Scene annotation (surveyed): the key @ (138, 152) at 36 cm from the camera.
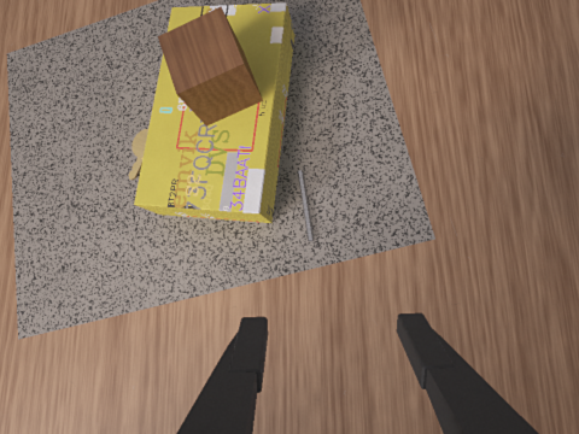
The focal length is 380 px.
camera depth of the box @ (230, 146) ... 30 cm
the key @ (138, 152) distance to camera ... 36 cm
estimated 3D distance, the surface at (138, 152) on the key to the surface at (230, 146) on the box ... 11.4 cm
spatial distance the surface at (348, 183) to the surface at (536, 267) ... 15.4 cm
